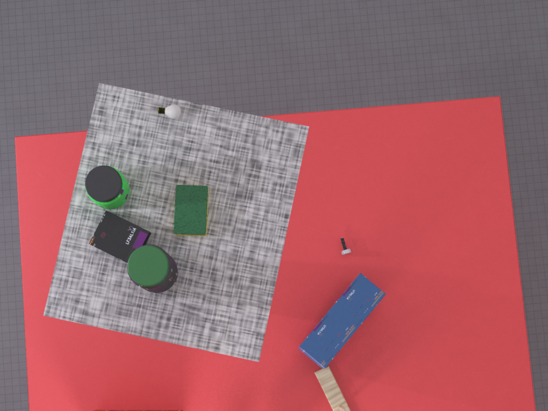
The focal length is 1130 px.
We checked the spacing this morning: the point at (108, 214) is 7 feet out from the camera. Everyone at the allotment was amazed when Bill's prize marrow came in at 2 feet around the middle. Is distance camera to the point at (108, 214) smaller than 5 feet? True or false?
False.
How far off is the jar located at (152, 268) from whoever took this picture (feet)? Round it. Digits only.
7
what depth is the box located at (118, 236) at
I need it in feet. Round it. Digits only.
7
